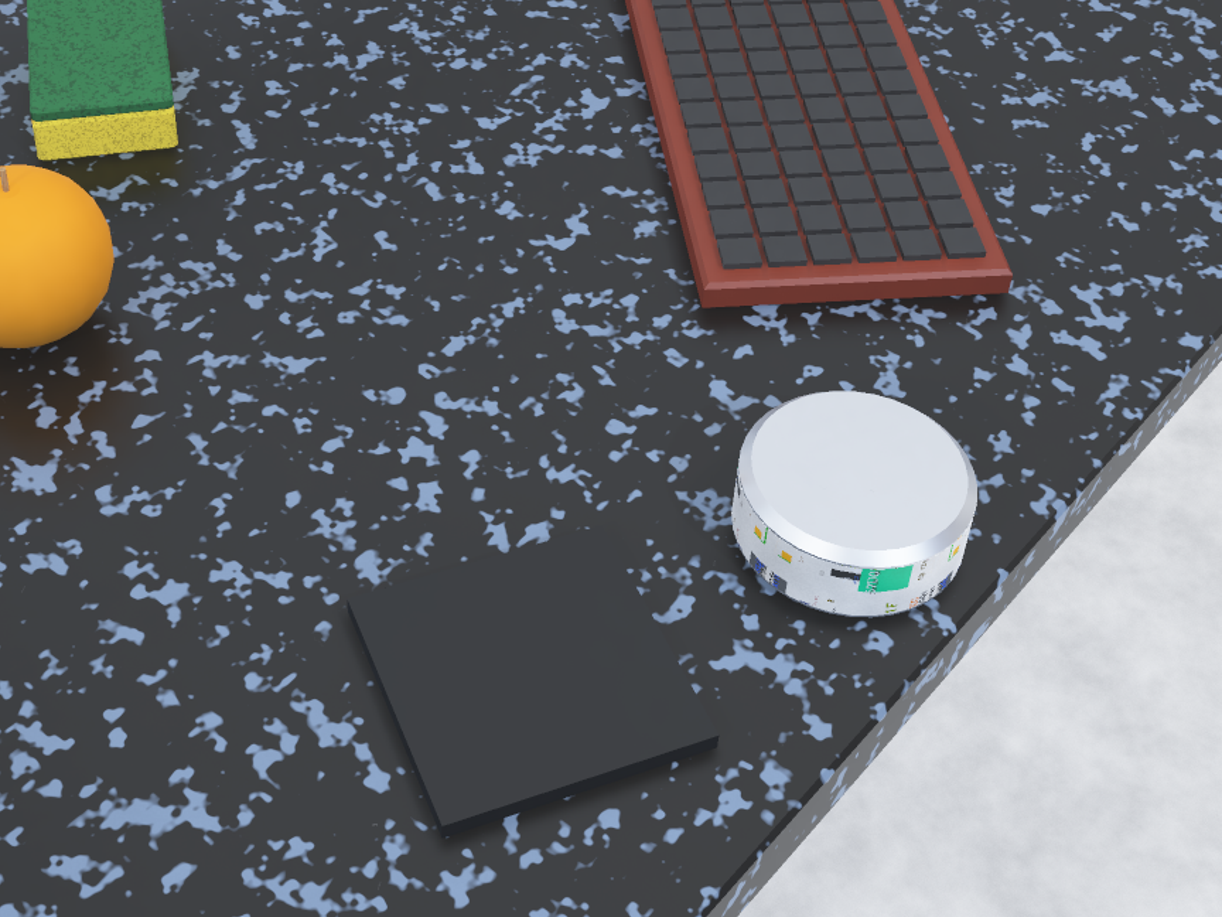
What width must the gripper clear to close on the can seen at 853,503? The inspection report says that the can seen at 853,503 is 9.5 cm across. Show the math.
Actual size = 9.5 cm, as given
So the width is 9.5 cm.
